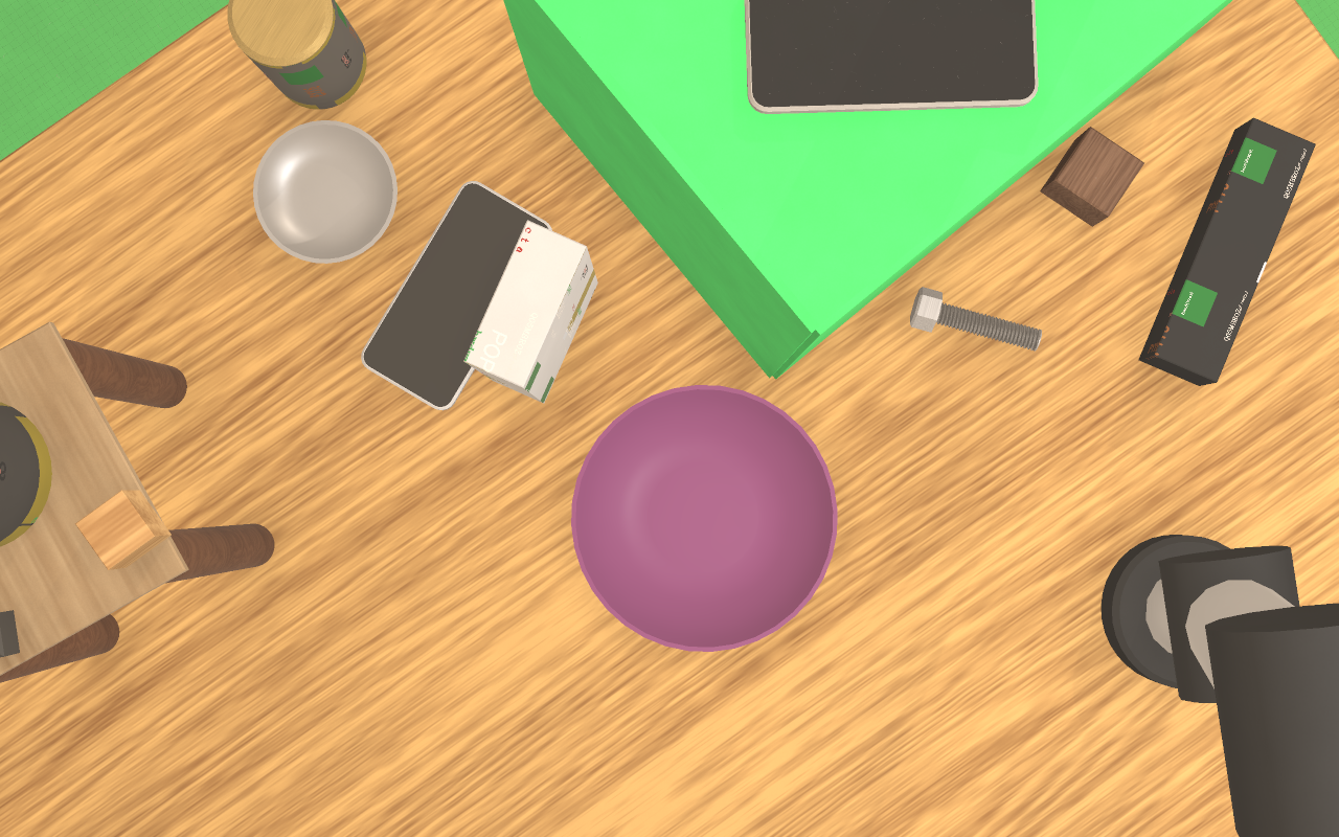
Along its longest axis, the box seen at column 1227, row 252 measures 18 cm.
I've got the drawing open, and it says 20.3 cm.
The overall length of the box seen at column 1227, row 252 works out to 20.3 cm.
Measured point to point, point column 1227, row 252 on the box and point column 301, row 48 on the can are 69.9 cm apart.
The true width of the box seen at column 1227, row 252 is 5.9 cm.
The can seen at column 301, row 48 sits 112.9 cm from the camera.
